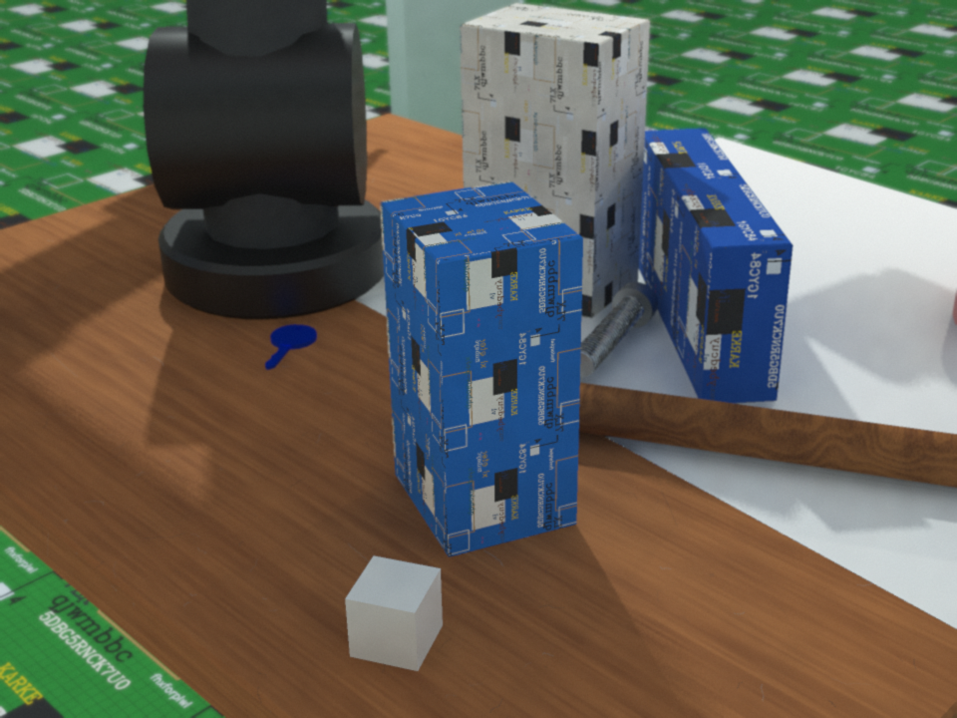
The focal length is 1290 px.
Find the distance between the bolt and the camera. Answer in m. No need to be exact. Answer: 0.72 m
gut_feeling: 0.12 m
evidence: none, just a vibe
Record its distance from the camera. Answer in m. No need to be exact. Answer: 0.72 m
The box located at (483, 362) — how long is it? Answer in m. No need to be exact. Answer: 0.16 m
